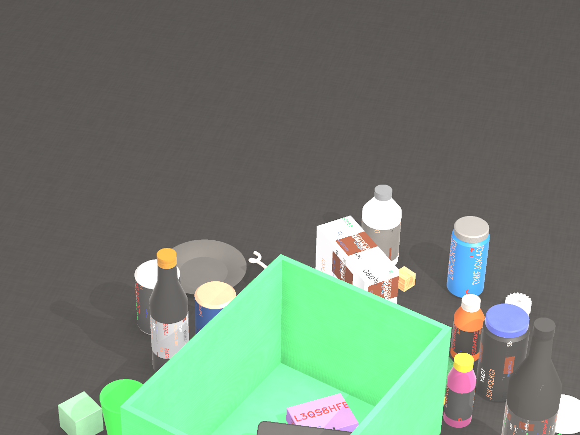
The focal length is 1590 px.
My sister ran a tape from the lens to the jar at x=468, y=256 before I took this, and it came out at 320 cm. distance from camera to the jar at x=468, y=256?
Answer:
320 cm
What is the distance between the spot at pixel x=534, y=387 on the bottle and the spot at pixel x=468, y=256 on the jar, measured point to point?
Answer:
53 cm
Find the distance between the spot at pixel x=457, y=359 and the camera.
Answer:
291 cm
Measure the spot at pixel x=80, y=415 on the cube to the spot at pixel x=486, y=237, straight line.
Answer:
89 cm
